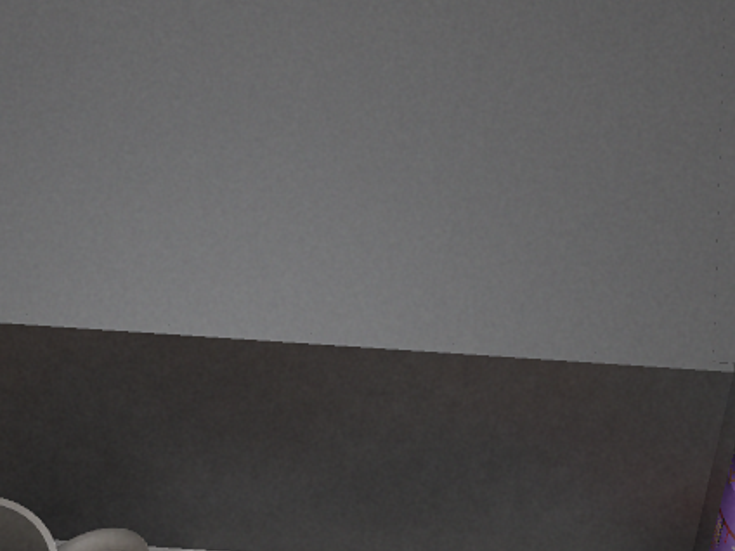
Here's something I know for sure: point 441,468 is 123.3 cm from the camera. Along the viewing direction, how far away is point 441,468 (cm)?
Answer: 123.3 cm.
